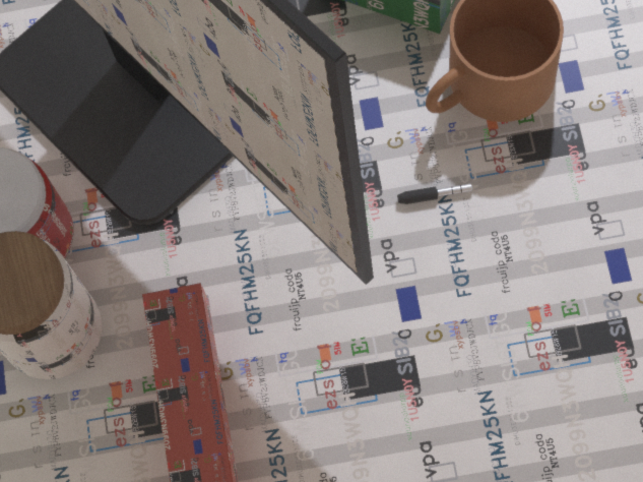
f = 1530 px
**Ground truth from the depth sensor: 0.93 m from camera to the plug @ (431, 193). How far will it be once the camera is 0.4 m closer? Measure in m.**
0.53

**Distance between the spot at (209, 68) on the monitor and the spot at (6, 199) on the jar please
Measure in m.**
0.19

